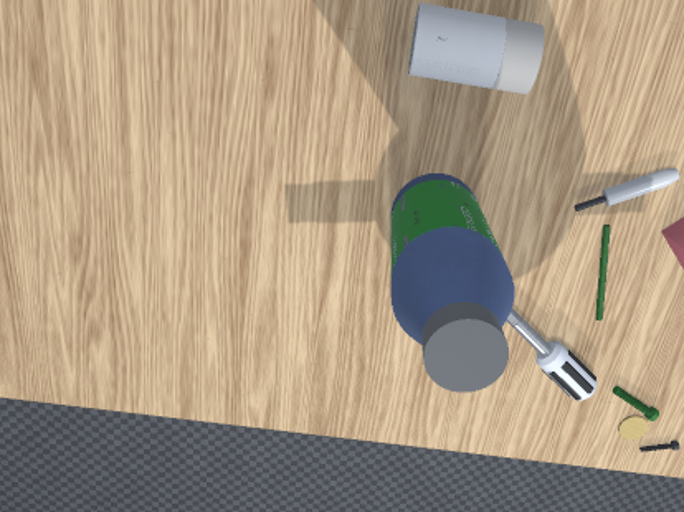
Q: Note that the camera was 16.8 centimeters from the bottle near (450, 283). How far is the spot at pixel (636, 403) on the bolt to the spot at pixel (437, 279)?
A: Approximately 18.7 centimeters.
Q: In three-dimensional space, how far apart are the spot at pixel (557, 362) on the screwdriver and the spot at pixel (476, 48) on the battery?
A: Approximately 15 centimeters.
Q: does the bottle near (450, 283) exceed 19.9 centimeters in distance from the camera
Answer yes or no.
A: No.
